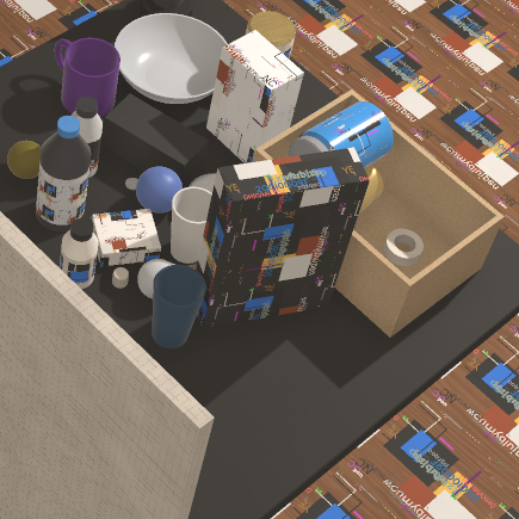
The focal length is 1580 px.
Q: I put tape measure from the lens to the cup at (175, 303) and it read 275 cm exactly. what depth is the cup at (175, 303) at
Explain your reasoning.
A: Distance: about 275.0 cm, as given
No estimate is needed, so the answer is 275.0 cm.
